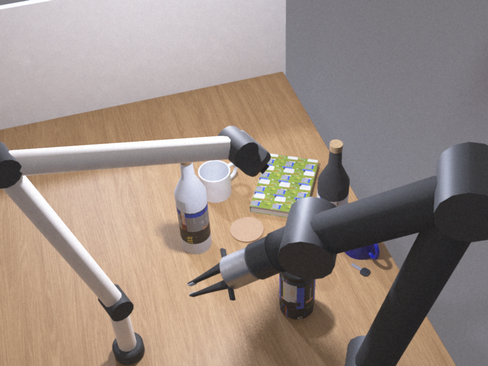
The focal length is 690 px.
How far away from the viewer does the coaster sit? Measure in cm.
Roughly 179 cm from the viewpoint.
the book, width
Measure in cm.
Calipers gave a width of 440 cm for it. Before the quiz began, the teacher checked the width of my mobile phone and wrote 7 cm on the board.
I think there's been a mix-up: it looks like 15 cm, not 440 cm.
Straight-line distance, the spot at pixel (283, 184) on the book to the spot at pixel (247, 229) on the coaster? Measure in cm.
It comes to 18 cm.
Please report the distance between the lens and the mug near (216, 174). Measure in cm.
Depth: 191 cm.
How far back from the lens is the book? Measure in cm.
It's 188 cm away.
